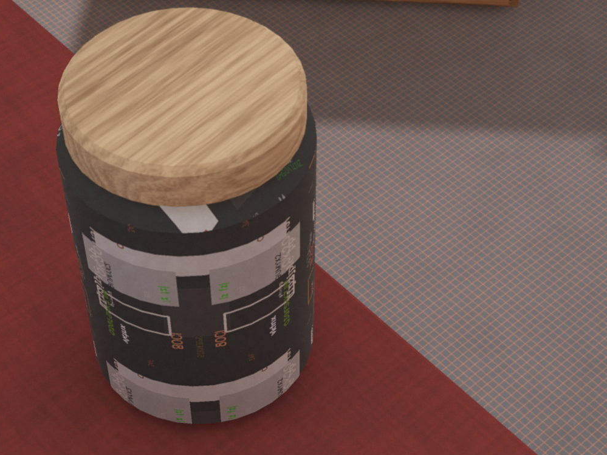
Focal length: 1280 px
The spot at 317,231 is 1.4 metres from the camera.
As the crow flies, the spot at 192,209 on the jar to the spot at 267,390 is 0.087 metres.
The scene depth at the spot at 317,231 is 1.4 metres.
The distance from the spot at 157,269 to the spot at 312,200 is 0.049 metres.
